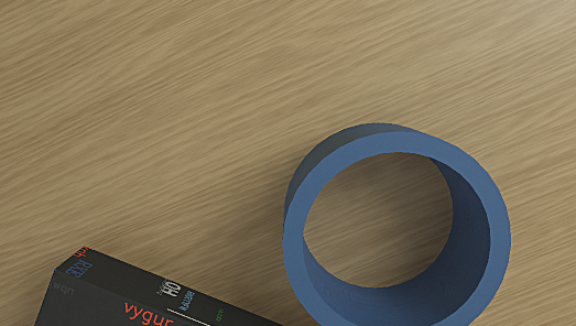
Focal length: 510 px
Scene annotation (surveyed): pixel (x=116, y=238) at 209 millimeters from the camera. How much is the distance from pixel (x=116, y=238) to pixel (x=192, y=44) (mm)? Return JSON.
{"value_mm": 84}

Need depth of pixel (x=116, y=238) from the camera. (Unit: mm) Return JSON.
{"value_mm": 209}

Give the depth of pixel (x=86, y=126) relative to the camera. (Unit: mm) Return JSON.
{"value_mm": 202}

